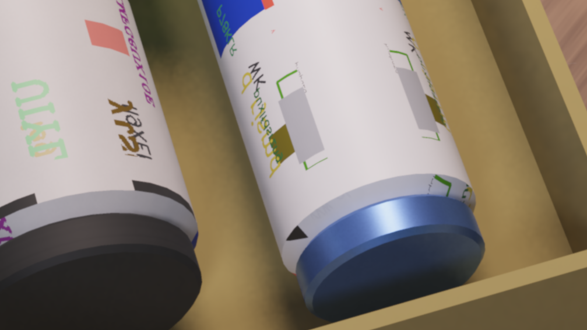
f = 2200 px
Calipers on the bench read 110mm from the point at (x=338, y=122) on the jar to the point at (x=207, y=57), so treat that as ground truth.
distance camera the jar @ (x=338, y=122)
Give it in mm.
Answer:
728 millimeters
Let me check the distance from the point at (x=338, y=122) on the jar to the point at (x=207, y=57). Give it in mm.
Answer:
110 millimeters
